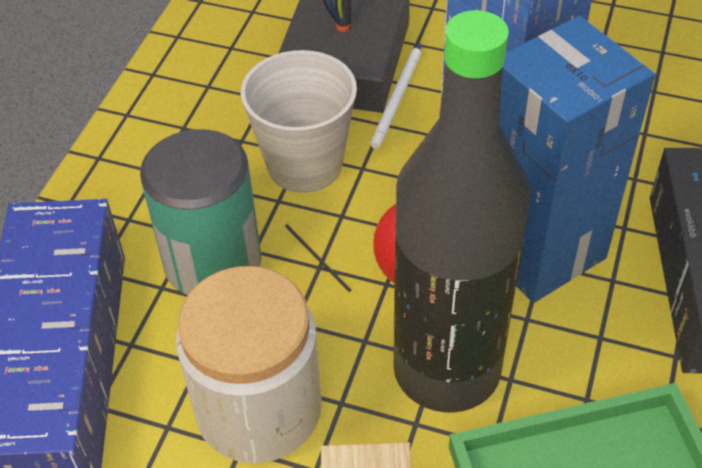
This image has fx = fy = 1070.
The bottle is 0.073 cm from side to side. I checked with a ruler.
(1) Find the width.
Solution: About 0.073 m, going by the photo. Is 0.073 cm a typo?
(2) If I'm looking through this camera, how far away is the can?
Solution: About 0.706 m.
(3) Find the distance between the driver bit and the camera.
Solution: About 0.808 m.
